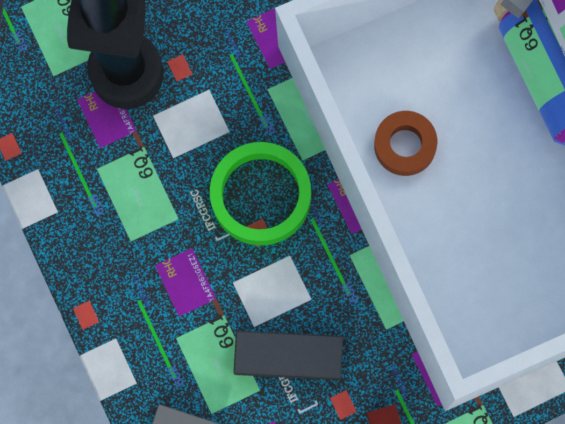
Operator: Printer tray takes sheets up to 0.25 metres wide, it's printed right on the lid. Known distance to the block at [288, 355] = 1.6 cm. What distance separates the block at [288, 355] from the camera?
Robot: I think there's been a mix-up: it looks like 1.56 metres, not 1.6 cm.
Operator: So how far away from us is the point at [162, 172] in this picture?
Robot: The depth is 1.62 metres.
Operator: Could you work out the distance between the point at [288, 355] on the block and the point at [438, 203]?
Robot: About 0.21 metres, straight-line.
